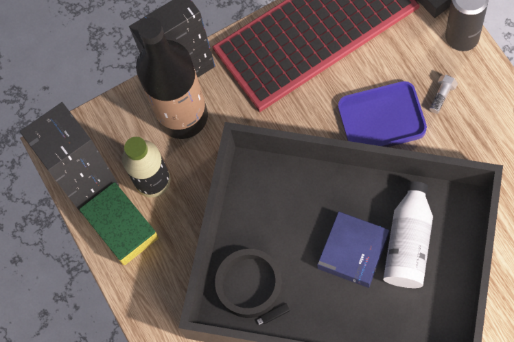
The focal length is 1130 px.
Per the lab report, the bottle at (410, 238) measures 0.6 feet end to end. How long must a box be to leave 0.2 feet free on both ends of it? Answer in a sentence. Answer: Going by the figure you gave, it's 1 foot.
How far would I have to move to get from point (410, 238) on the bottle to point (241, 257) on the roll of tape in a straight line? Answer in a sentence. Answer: From point (410, 238) on the bottle to point (241, 257) on the roll of tape it is 1 foot.
